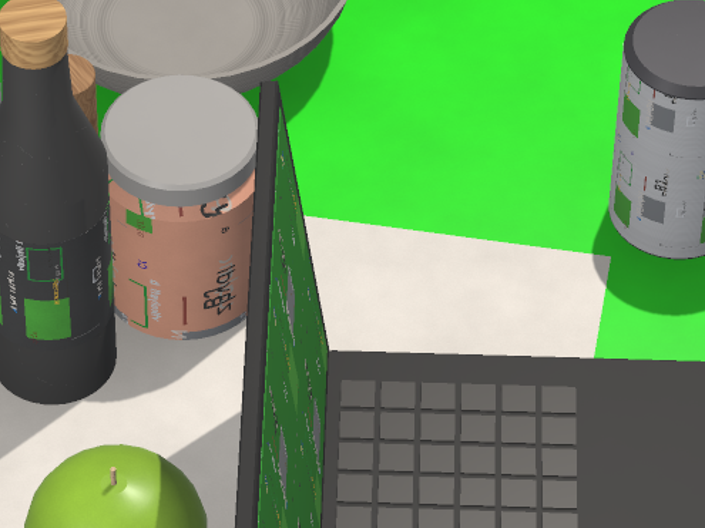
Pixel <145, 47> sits 2.09 m from the camera.
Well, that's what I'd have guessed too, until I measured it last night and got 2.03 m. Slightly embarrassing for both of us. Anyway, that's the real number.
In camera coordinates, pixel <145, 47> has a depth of 2.03 m.
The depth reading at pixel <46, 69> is 1.74 m.
